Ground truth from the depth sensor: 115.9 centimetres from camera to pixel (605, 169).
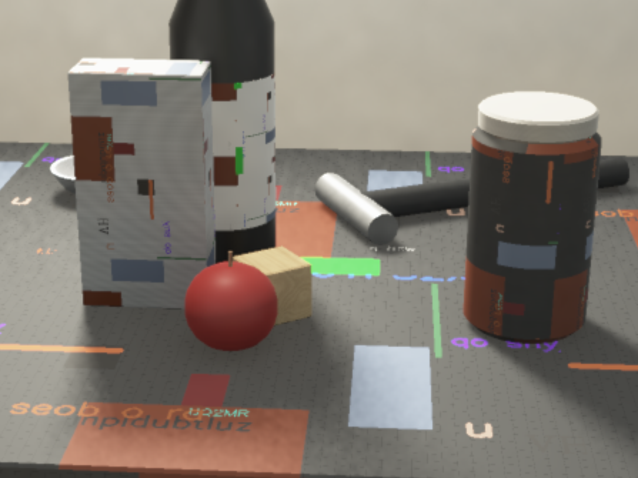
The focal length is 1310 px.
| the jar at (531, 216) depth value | 83.5 centimetres. |
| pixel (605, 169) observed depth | 115.9 centimetres. |
